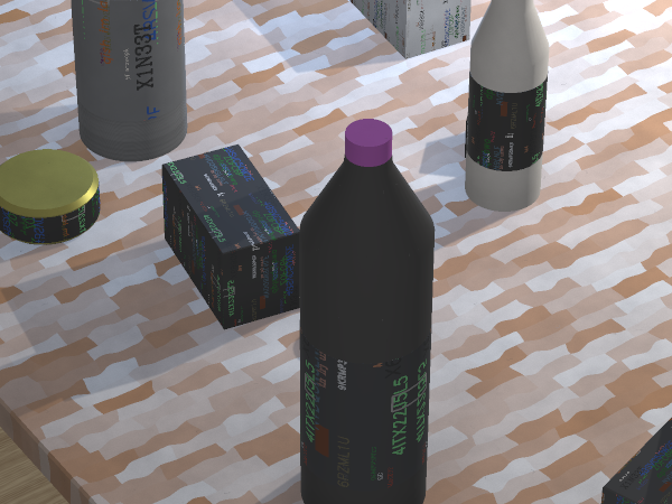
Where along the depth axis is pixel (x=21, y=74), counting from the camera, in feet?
I'd estimate 7.9 ft.

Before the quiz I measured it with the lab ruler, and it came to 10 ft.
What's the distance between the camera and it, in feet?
That's given as 10 ft.

